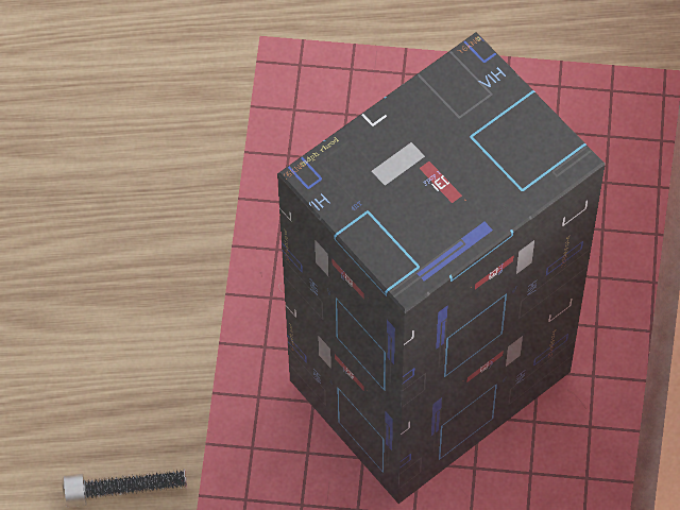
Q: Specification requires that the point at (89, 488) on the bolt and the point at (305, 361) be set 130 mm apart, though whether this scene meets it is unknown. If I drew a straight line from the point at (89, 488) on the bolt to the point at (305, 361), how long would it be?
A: About 96 mm.
